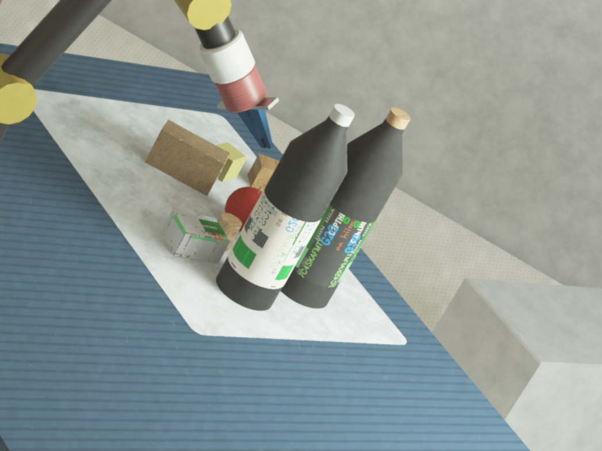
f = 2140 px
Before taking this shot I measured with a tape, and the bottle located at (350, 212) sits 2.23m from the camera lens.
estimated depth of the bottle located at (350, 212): 2.23m
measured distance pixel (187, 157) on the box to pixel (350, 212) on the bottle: 0.24m
